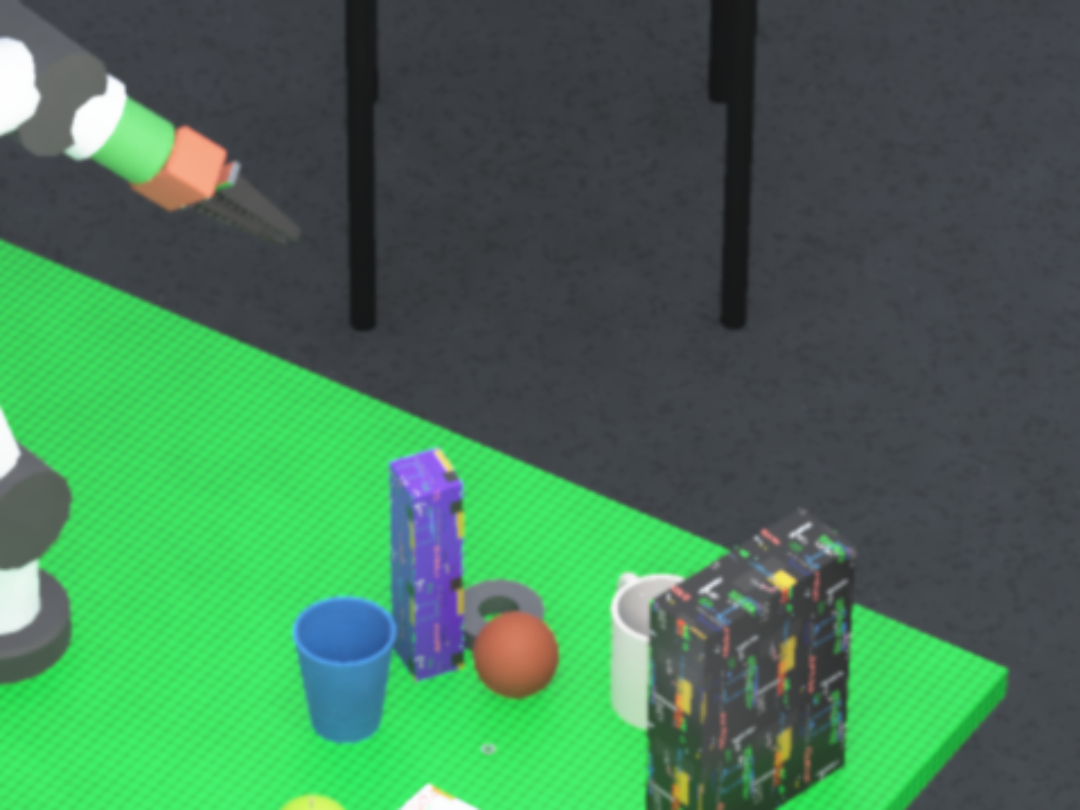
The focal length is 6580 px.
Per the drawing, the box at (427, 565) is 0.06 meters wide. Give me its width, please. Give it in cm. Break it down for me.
Physical size = 6.0 cm (as stated)
There's nothing to calculate: the width is 6.0 cm.
